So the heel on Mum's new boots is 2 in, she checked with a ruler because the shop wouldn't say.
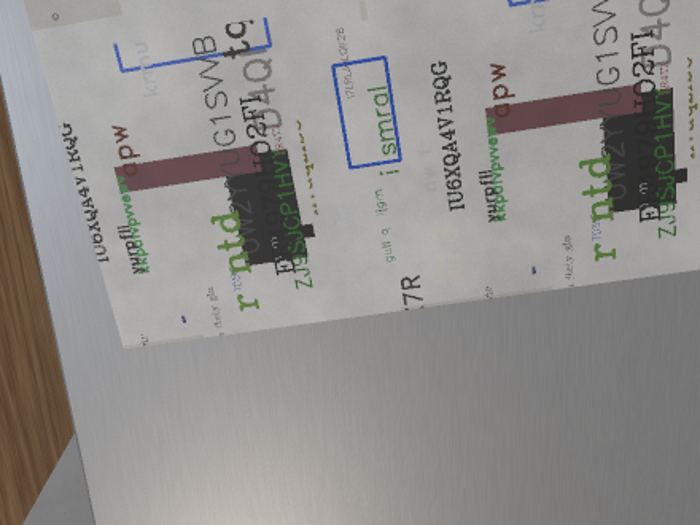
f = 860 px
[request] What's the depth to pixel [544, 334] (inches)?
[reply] 17
